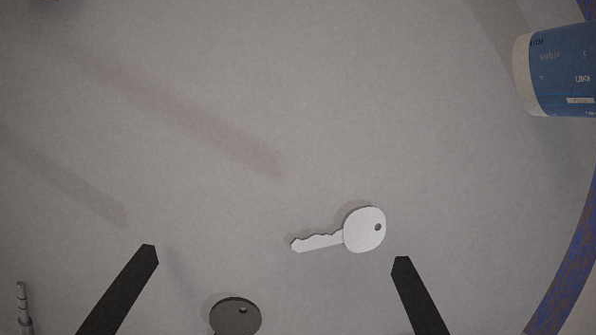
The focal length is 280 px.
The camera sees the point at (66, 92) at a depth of 9 centimetres.
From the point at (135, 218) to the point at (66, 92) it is 7 centimetres.
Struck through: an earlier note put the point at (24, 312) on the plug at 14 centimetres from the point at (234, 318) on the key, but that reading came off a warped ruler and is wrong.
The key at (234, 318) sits 12 centimetres from the camera.
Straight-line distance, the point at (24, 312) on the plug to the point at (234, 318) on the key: 13 centimetres.
